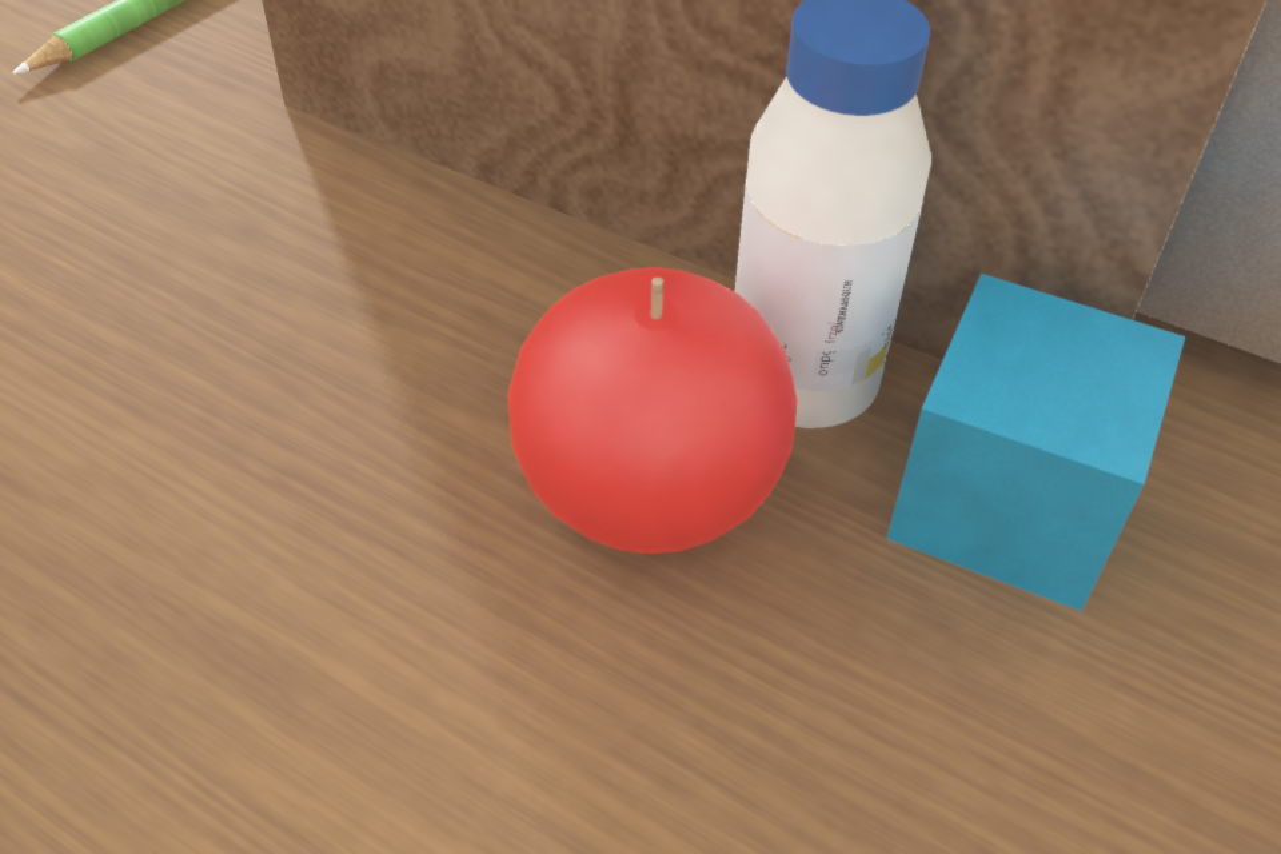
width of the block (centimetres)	4.9
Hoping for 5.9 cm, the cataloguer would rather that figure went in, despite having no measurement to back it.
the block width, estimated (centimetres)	4.9
